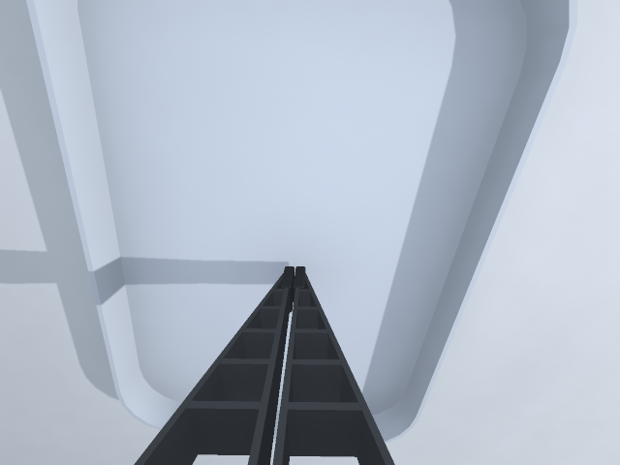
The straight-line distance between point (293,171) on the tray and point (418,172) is 64 mm.
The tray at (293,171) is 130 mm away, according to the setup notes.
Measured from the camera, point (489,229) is 122 mm away.
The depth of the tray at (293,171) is 130 mm.
